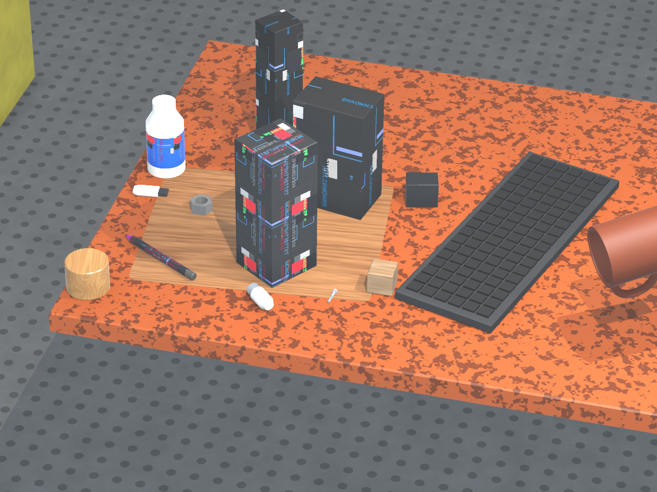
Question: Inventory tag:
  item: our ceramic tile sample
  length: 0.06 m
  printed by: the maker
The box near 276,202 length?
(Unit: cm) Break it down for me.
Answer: Distance ≈ 265.1 cm
Opposite edges: (276, 120), (276, 285)
Size in the image = 285 - 120 = 165 px
Focal length ≈ 2210 px
Actual size = distance * size in the image / focal length = 265.1 * 165 / 2210 = 19.8 cm
